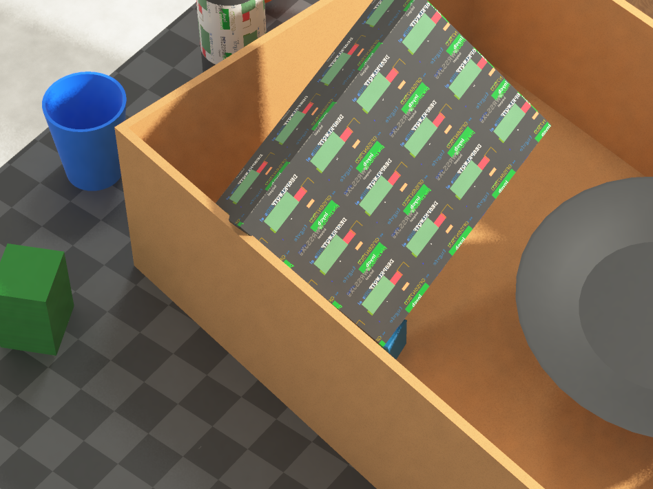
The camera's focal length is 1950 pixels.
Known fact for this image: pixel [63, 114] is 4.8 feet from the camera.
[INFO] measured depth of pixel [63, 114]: 4.8 feet
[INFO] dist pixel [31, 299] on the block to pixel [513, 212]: 1.2 feet
